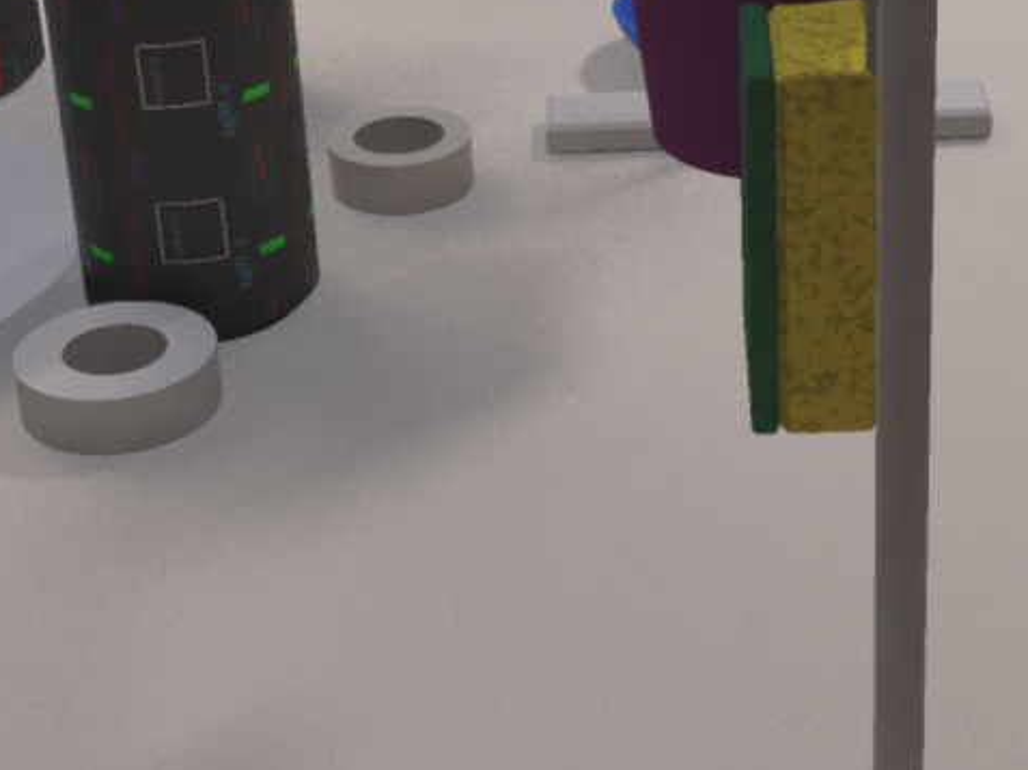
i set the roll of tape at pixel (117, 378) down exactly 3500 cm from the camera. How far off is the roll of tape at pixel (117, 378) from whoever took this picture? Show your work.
3500 cm can't be right, so I'll go by the picture.
Physical size ≈ 5.9 cm
Edge pixels: (19, 392), (219, 364)
Apparent size = √((219 − 19)² + (392 − 364)²) = 202 px
Focal length ≈ 2770 px
Distance from the camera = focal length × physical size / apparent size = 2770 × 5.9 / 202 = 80.9 cm
